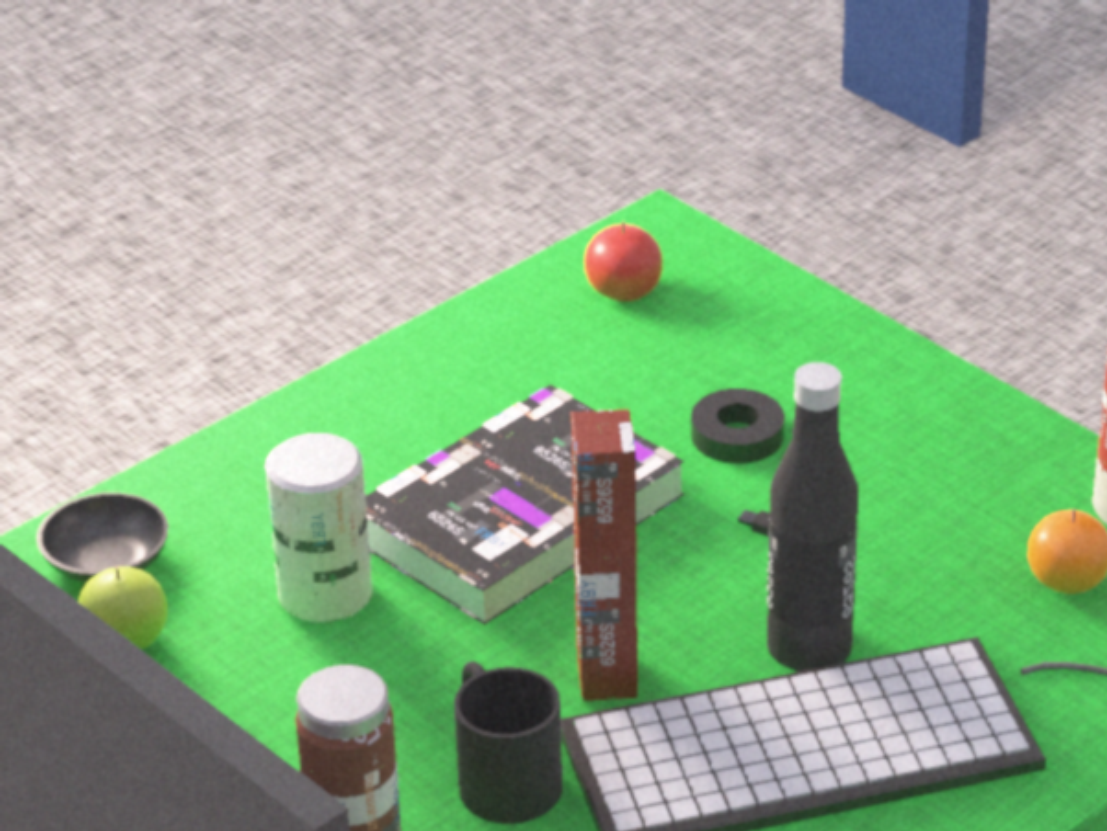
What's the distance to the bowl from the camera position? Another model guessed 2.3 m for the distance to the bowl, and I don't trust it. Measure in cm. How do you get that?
Real size ≈ 9.1 cm
Edge pixels: (40, 547), (168, 522)
Apparent size = √((168 − 40)² + (547 − 522)²) = 130 px
Focal length ≈ 3290 px
Distance from the camera = focal length × real size ÷ apparent size = 3290 × 9.1 ÷ 130 = 230.3 cm
